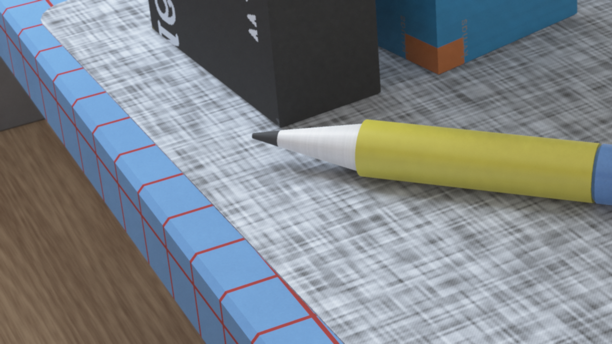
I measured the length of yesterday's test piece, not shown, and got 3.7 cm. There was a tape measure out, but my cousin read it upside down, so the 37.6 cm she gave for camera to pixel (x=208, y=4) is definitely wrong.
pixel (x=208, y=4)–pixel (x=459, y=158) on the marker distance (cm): 11.2
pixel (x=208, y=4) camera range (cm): 50.9
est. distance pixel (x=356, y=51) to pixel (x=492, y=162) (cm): 7.4
